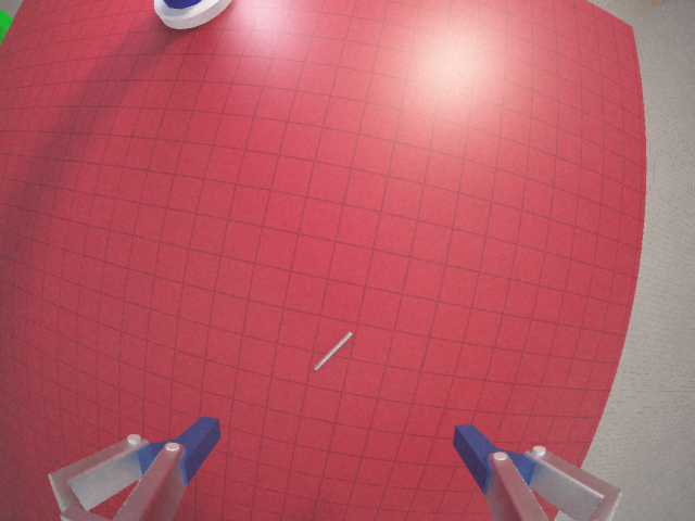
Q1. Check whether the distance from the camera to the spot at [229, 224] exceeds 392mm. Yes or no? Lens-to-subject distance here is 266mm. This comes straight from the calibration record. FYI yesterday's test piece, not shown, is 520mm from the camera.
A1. no

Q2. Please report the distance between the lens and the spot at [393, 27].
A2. 264mm

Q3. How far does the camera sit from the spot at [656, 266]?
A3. 1121mm

